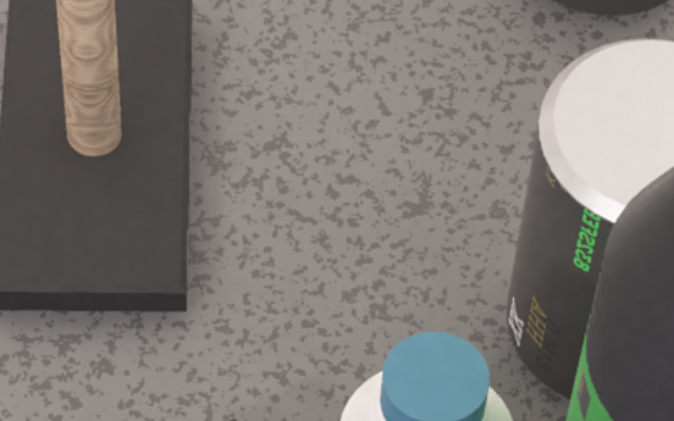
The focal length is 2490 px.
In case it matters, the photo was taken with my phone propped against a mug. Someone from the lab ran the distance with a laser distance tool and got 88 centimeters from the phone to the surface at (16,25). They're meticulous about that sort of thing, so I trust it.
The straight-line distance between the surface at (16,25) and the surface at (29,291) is 11 centimeters.
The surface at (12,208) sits 83 centimeters from the camera.
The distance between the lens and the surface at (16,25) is 88 centimeters.
